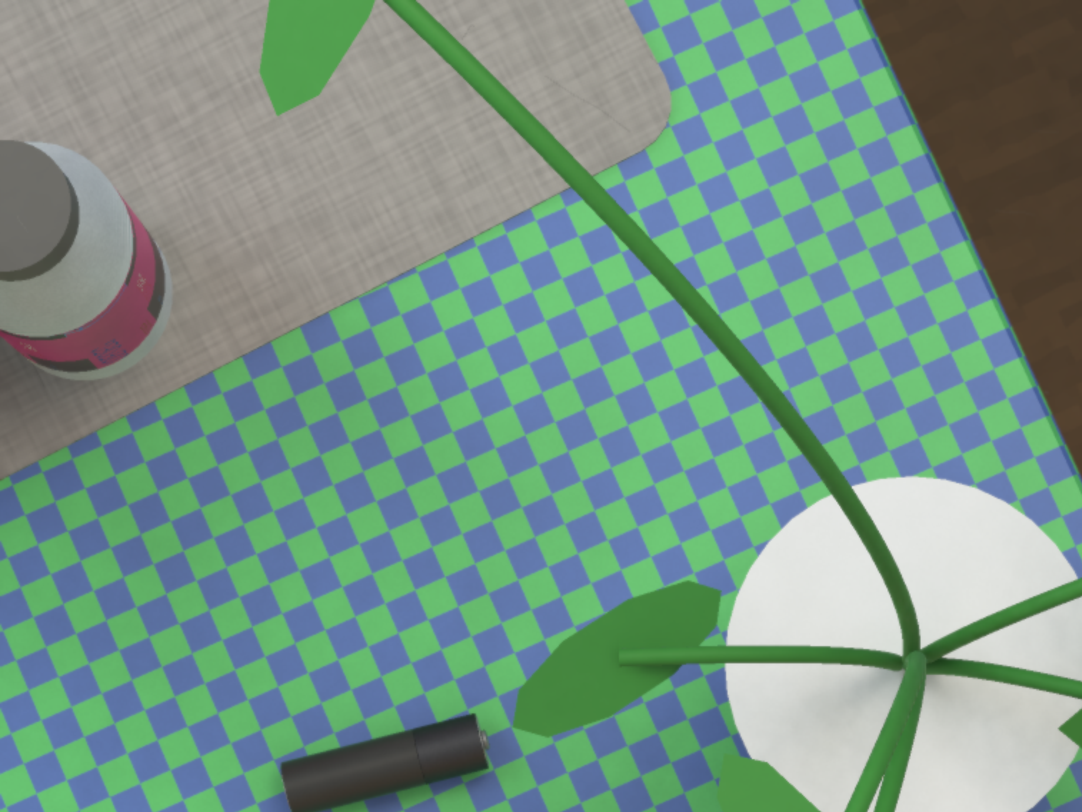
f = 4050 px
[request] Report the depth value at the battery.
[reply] ~997 mm
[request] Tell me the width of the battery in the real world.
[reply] ~14 mm
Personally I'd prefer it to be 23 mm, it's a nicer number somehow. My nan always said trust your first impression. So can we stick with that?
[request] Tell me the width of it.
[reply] ~14 mm
